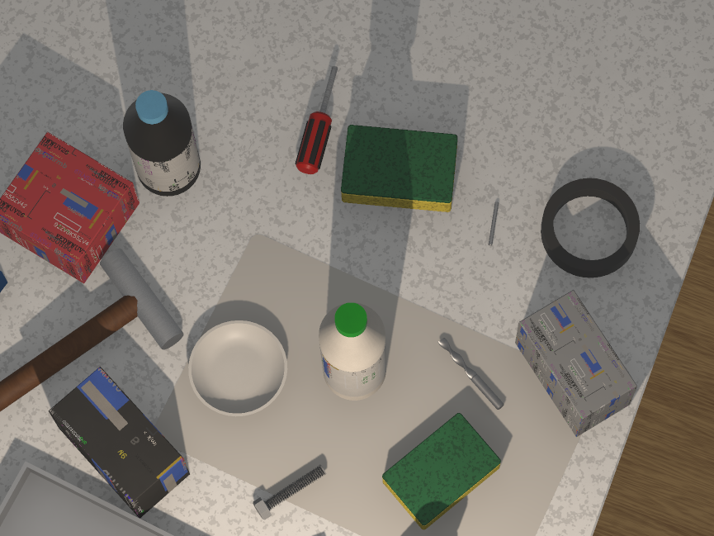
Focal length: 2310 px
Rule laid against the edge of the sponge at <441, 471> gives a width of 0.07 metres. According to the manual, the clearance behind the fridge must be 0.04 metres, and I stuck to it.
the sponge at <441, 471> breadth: 0.07 metres
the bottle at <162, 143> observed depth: 2.35 metres
